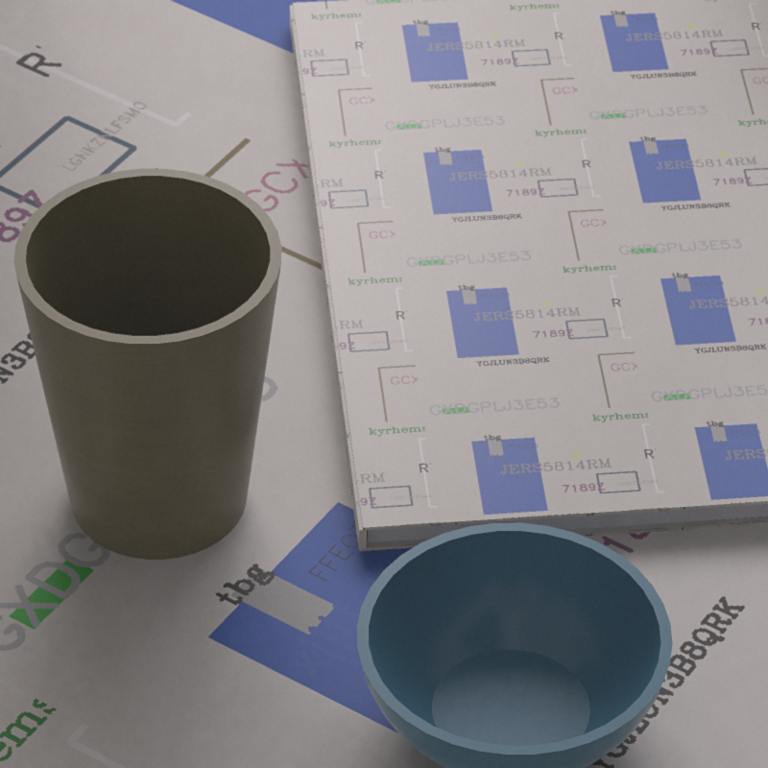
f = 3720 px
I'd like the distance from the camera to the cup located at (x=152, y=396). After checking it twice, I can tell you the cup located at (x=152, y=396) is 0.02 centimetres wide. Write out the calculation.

0.02 centimetres can't be right, so I'll go by the picture.
True size ≈ 6.2 cm
Edge pixels: (43, 389), (270, 335)
Size in pixels = √((270 - 43)² + (389 - 335)²) = 233 px
Distance = focal length · true size / size in pixels = 3720 · 6.2 / 233 = 99.0 cm
